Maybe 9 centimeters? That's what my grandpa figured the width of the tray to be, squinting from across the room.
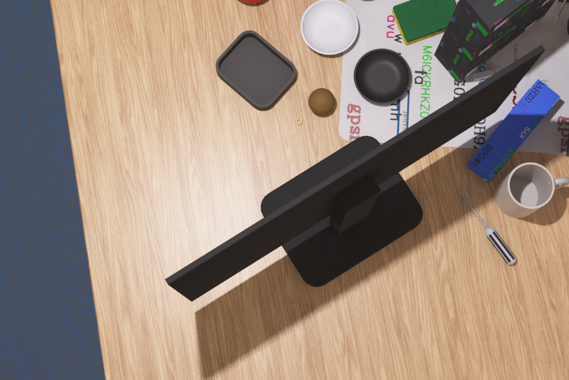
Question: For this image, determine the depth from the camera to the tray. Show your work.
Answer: True size ≈ 11.9 cm
Edges: (228, 46), (283, 94)
Size in pixels = √((283 − 228)² + (94 − 46)²) = 73 px
Focal length ≈ 1120 px
Depth = focal length × true size ÷ size in pixels = 1120 × 11.9 ÷ 73 = 182.6 cm
